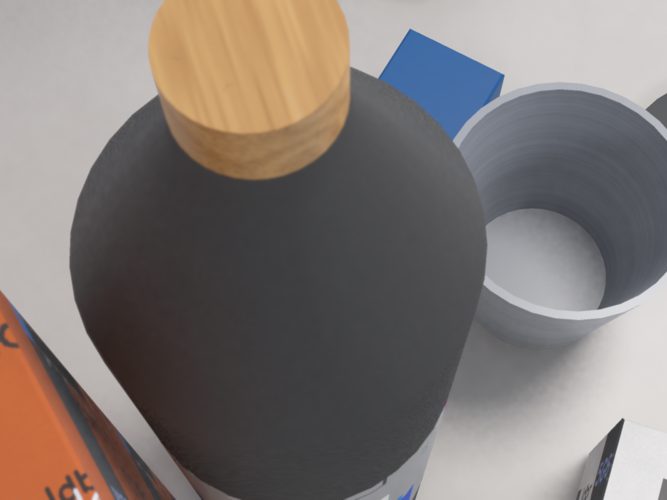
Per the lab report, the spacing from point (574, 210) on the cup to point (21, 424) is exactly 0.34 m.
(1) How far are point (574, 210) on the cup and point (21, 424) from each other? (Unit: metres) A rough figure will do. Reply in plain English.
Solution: The straight-line distance between point (574, 210) on the cup and point (21, 424) is 0.34 m.
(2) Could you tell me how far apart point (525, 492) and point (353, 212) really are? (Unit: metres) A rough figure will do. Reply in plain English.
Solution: Straight-line distance, point (525, 492) to point (353, 212): 0.29 m.
